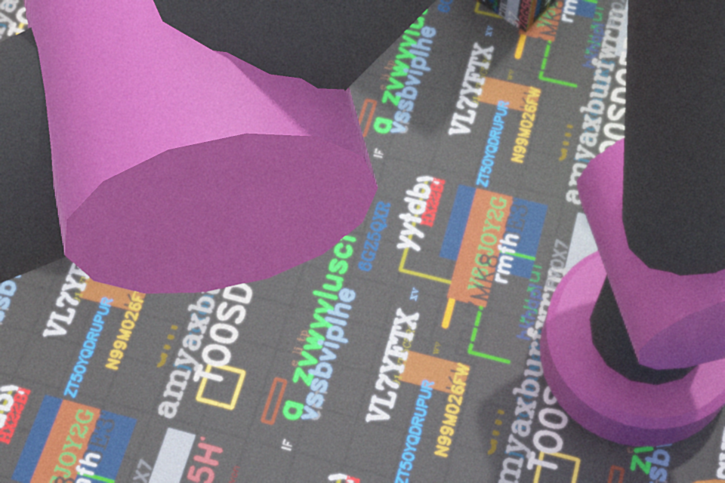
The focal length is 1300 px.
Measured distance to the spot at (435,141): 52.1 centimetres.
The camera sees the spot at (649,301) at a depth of 37.2 centimetres.
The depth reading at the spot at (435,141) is 52.1 centimetres.
